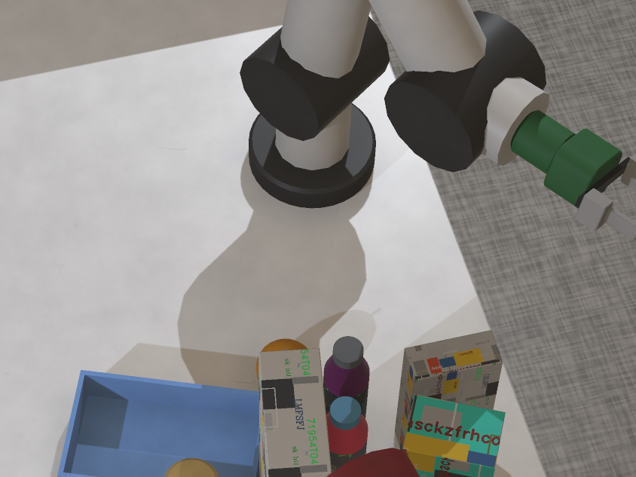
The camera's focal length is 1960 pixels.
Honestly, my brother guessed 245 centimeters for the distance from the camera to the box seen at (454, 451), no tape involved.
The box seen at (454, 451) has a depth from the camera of 181 centimeters.
